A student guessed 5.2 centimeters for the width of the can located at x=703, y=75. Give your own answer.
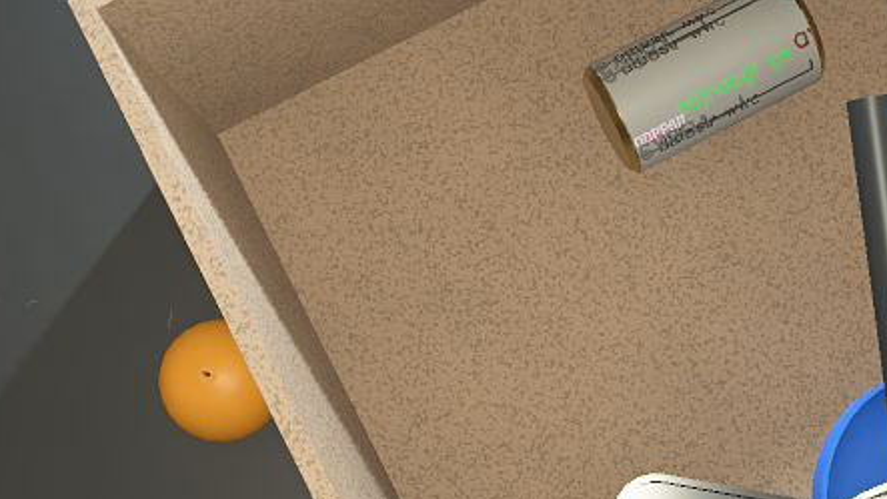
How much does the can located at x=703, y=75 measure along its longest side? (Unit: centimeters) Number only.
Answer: 12.7
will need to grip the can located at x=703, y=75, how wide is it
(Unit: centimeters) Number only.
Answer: 6.4
